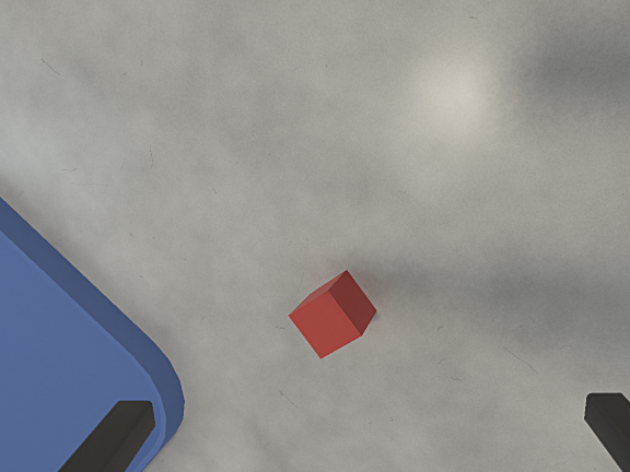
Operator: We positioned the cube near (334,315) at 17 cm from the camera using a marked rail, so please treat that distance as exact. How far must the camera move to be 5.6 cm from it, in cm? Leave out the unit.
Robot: 11.4
